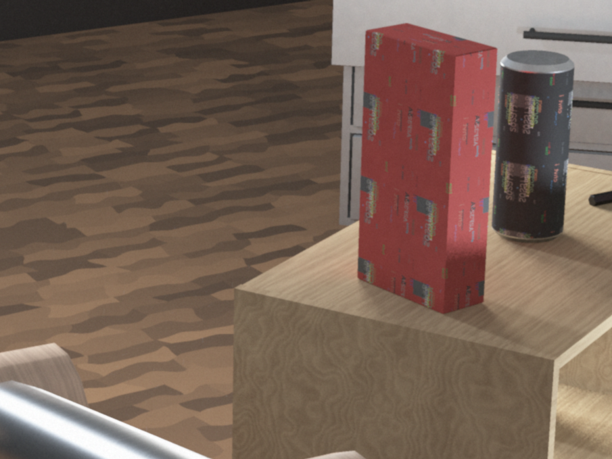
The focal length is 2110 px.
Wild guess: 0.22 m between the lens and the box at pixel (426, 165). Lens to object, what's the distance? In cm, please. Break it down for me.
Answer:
Actual size ≈ 18.3 cm
Edges: (417, 302), (432, 30)
Size in pixels = √((432 − 417)² + (302 − 30)²) = 272 px
Depth = focal length × actual size ÷ size in pixels = 2110 × 18.3 ÷ 272 = 142.0 cm
